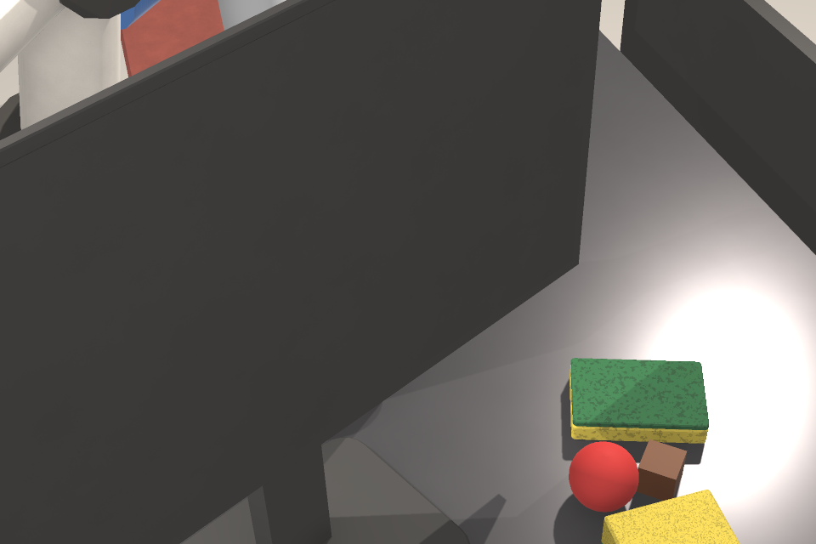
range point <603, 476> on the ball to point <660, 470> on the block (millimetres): 57
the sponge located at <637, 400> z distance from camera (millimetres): 1141
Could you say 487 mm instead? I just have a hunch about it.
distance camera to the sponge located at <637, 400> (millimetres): 1141
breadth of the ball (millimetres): 55
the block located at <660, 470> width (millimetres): 35
